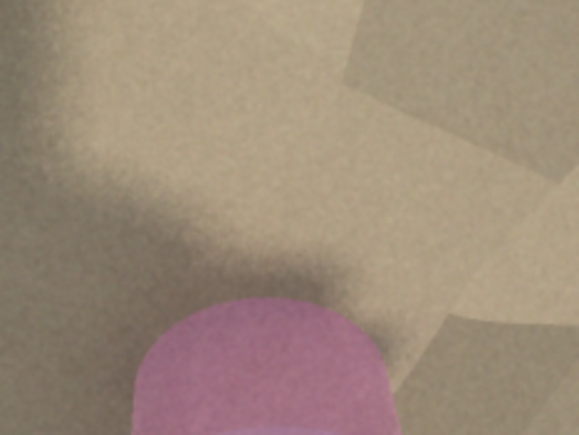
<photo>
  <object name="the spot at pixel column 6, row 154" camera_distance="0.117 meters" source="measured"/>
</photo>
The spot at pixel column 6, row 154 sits 0.117 meters from the camera.
